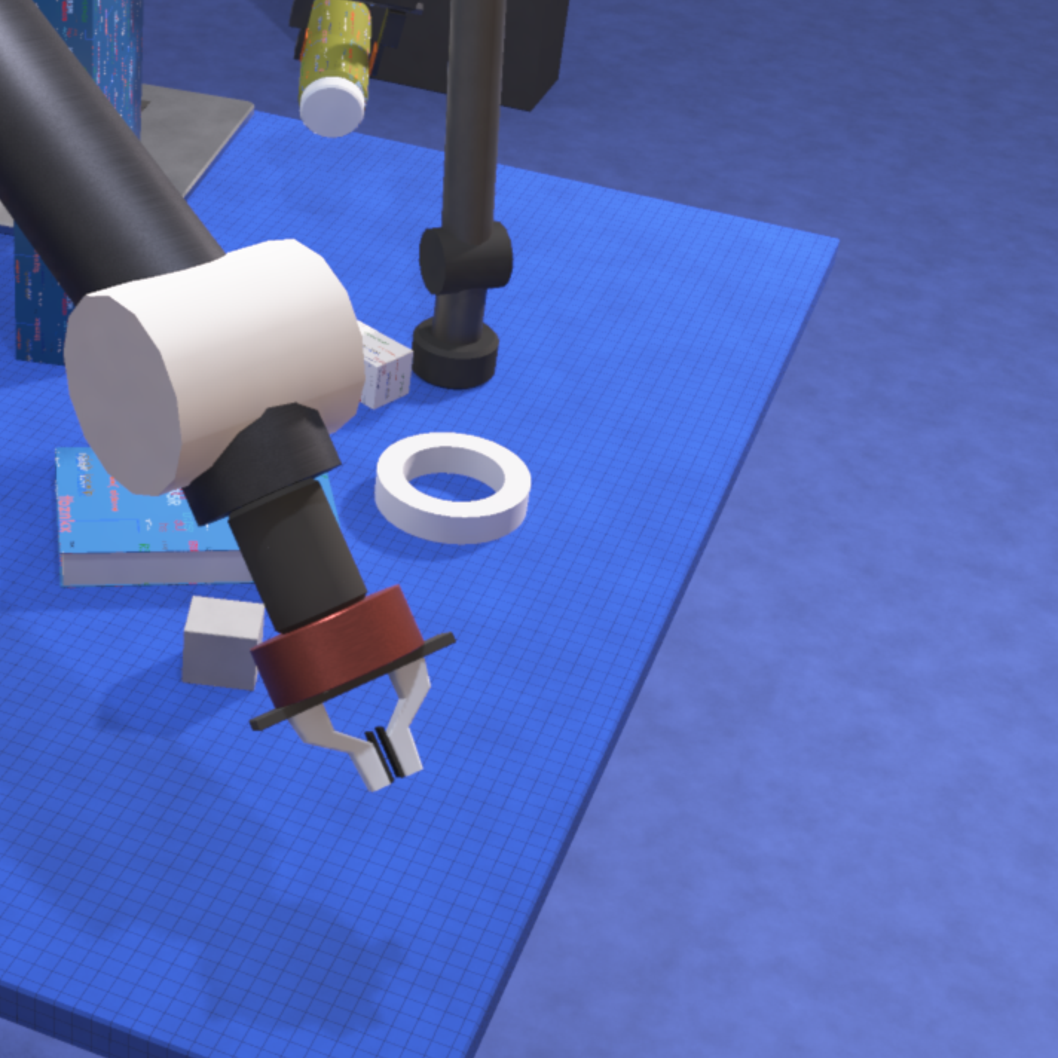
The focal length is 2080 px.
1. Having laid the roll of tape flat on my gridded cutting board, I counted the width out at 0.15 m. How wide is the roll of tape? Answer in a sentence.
The span of the roll of tape from edge to edge is 0.15 m.
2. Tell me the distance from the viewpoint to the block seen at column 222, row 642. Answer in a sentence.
The distance between the lens and the block seen at column 222, row 642 is 1.8 m.
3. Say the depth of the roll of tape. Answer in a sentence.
The roll of tape is at a depth of 2.01 m.
